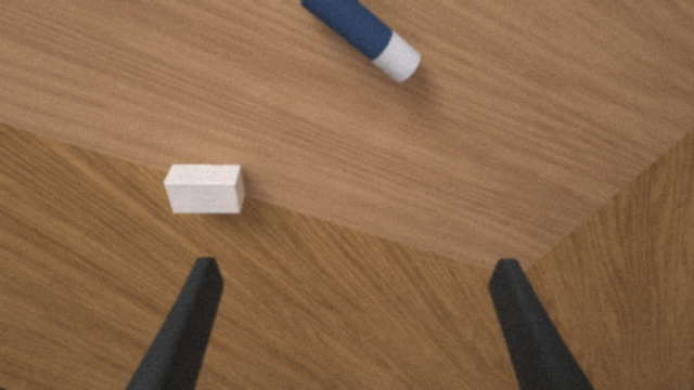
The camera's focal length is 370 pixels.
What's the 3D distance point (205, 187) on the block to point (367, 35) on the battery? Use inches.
5.2 in
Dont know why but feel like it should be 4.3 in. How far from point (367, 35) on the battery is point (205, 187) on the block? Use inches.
5.2 in
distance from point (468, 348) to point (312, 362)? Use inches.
7.1 in
